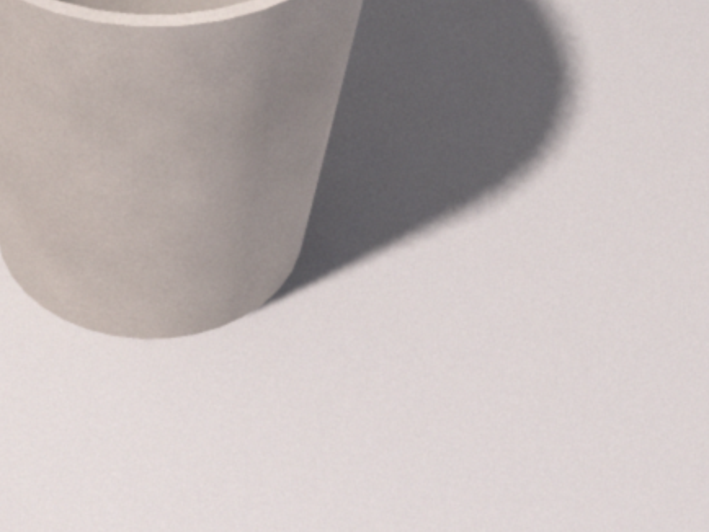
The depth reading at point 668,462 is 761 millimetres.
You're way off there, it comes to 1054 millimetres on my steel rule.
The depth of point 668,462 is 1054 millimetres.
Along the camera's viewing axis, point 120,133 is 1003 millimetres out.
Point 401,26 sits 1165 millimetres from the camera.
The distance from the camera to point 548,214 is 1115 millimetres.
